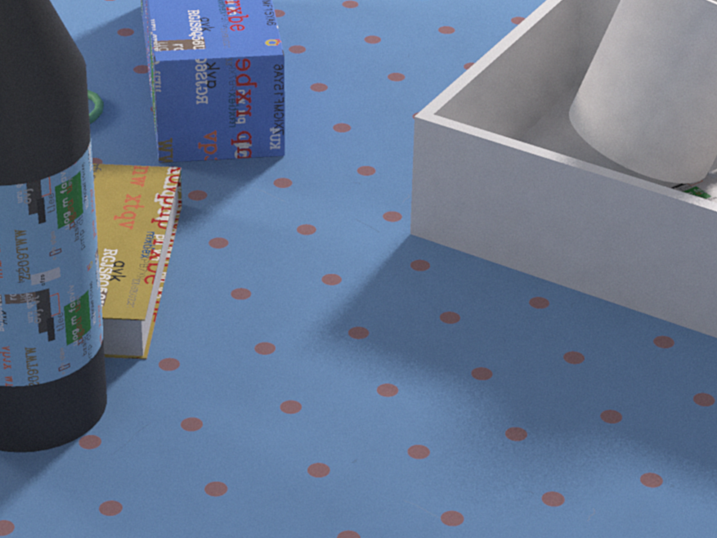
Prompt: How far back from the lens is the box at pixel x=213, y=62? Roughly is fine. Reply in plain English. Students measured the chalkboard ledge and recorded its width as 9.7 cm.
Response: The camera is separated from the box at pixel x=213, y=62 by 120 cm.

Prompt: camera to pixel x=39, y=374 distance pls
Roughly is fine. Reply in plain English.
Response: The distance from the camera to pixel x=39, y=374 is 99 cm.

